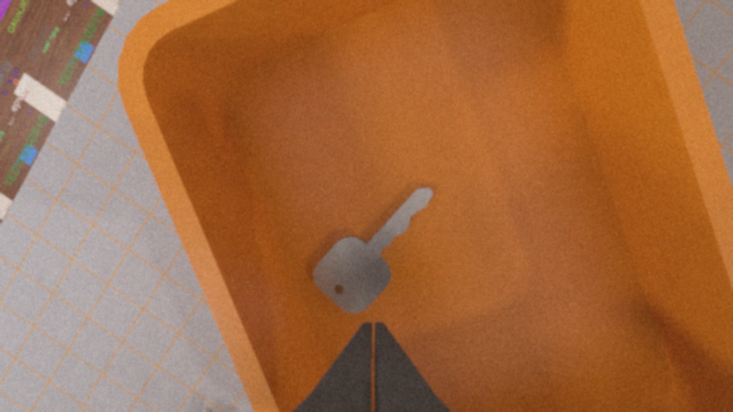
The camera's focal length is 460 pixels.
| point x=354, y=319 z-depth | 0.185 m |
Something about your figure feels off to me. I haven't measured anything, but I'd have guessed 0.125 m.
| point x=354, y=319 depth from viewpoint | 0.185 m |
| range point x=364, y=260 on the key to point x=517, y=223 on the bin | 0.06 m |
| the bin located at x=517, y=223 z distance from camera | 0.175 m |
